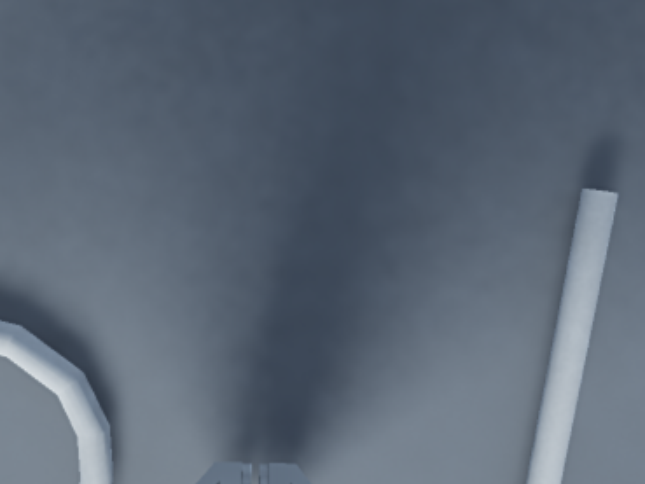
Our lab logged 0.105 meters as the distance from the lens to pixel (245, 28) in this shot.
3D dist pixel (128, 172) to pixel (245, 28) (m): 0.025
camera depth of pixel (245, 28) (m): 0.105
